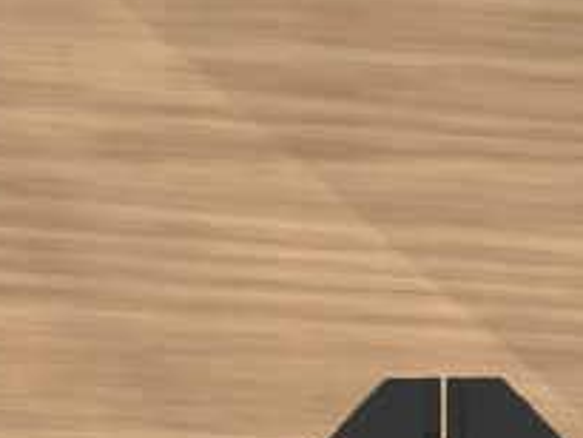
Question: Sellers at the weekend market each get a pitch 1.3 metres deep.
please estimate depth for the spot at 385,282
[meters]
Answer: 0.317 metres.

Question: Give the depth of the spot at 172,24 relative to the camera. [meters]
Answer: 0.306 metres.

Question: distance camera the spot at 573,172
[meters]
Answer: 0.303 metres.

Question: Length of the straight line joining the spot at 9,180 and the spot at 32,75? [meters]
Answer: 0.026 metres.

